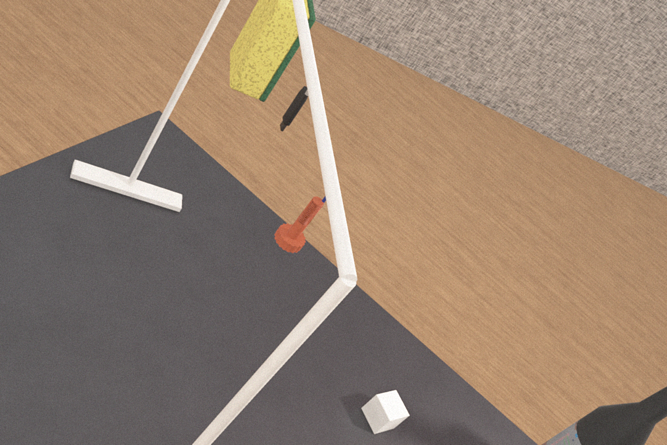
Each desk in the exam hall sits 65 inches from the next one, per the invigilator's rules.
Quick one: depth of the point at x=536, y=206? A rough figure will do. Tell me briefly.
It's roughly 133 inches from the lens.

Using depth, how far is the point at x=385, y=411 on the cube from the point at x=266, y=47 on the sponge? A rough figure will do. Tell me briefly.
Straight line: 21 inches.

